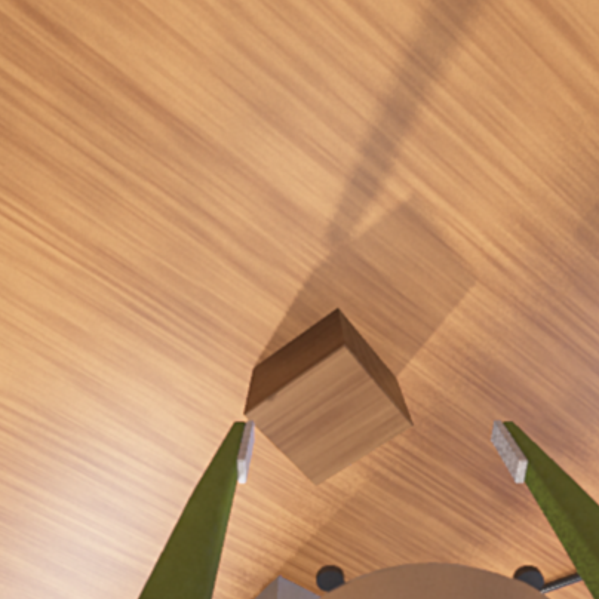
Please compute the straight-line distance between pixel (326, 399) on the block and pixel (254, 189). 3.1 in
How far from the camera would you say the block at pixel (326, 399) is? 6 in
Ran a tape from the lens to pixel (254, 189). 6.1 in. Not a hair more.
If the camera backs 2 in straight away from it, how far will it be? 8.1 in
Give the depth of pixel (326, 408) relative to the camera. 6 in
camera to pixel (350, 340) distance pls 6 in
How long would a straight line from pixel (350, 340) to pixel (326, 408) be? 1 in
